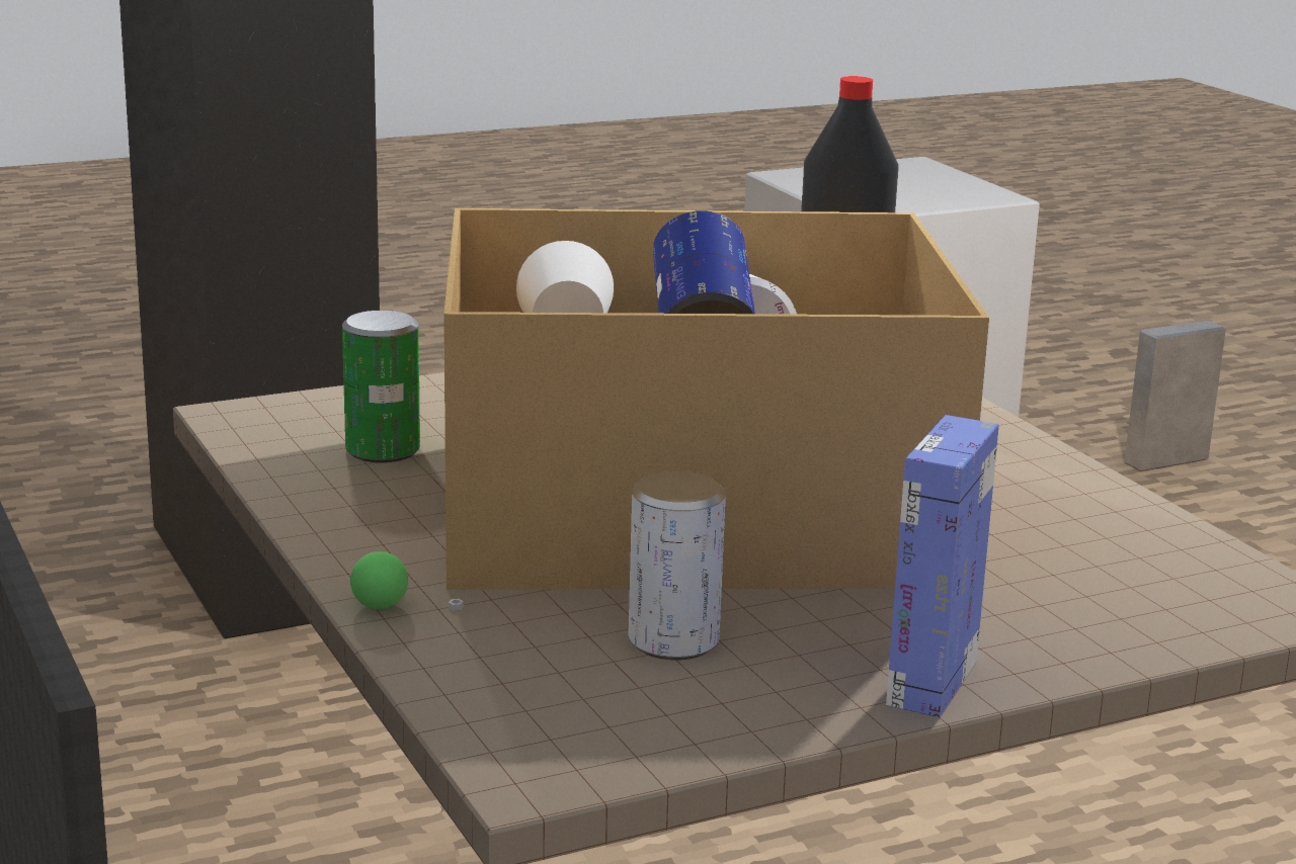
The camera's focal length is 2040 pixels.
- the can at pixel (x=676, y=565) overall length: 0.13 m.
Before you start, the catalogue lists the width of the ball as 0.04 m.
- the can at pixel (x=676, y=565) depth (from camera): 1.37 m.
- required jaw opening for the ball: 0.04 m.
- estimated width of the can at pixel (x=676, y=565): 0.06 m.
